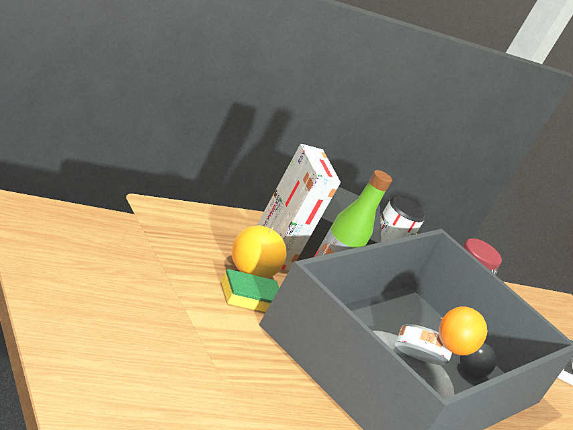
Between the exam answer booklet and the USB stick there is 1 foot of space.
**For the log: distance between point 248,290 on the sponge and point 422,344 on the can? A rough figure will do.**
Approximately 1 foot.

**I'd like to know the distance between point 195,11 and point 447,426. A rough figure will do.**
roughly 3 feet

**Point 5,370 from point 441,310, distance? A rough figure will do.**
It comes to 3 feet.

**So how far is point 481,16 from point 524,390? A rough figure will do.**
The distance is about 14 feet.

